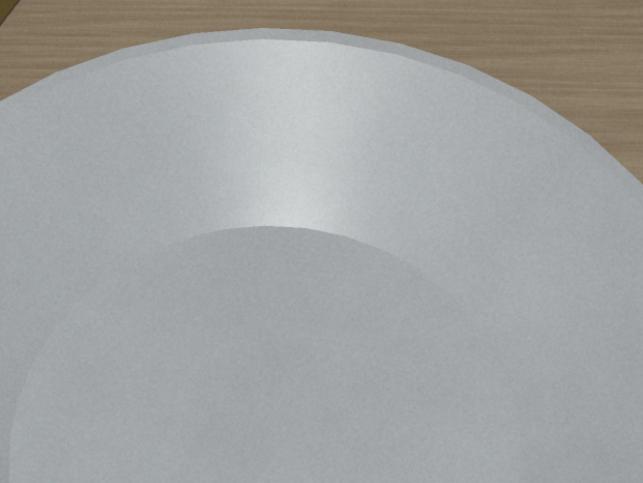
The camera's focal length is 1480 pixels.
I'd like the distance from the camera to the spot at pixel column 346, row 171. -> Its depth is about 290mm.
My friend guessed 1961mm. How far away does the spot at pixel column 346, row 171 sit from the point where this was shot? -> Looks like 290mm.
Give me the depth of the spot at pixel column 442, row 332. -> Estimated at 275mm.
